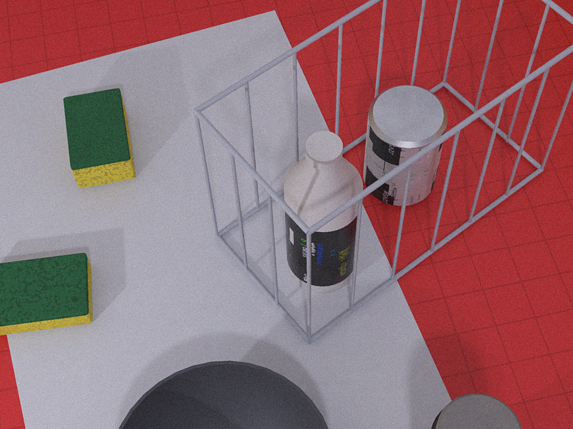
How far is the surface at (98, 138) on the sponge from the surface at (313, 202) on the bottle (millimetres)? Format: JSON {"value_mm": 285}
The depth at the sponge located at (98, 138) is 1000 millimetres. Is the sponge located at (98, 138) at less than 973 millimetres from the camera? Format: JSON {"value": false}
